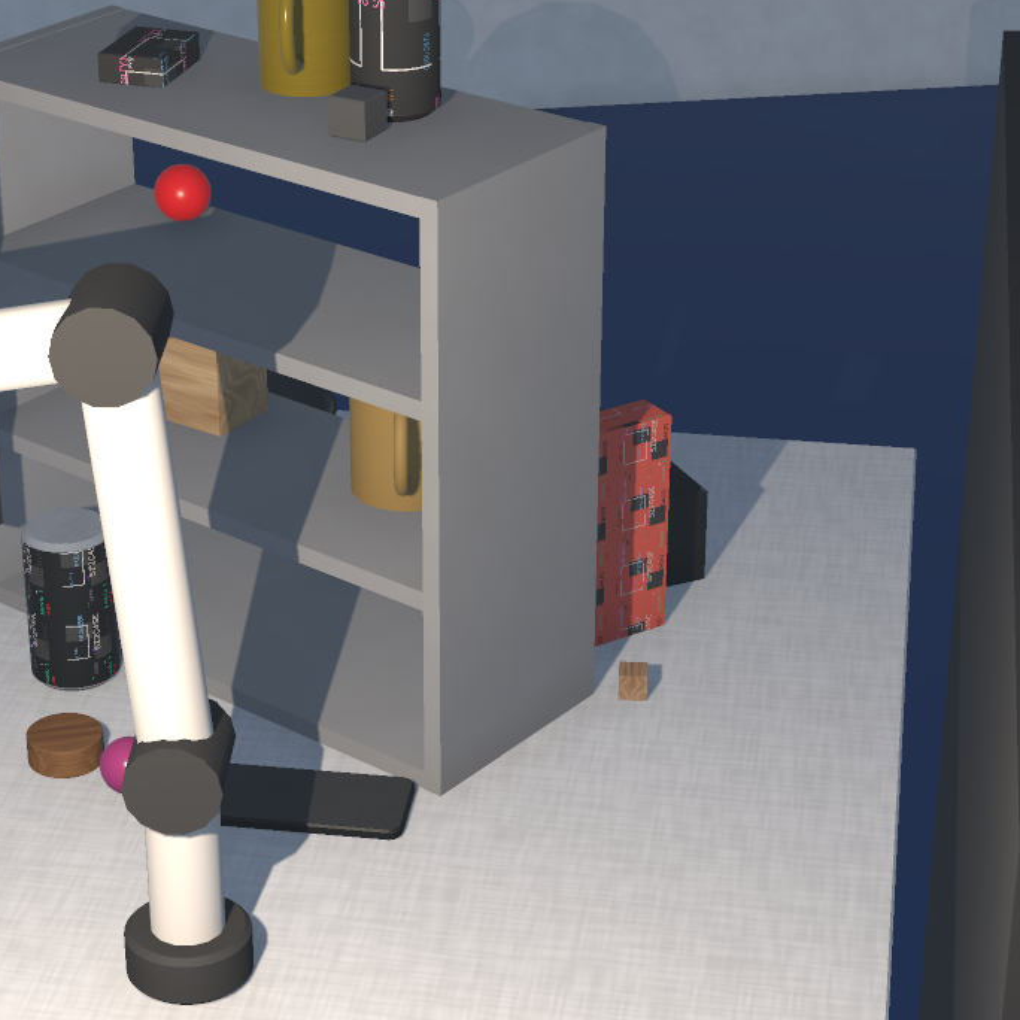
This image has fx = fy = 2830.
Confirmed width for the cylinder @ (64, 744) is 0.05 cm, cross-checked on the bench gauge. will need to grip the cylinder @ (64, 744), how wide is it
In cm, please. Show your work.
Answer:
0.05 cm can't be right, so I'll go by the picture.
Distance ≈ 197.2 cm
Edges: (27, 745), (103, 745)
Size in the image = 103 - 27 = 76 px
Physical size = distance · size in the image / focal length = 197.2 · 76 / 2830 = 5.3 cm
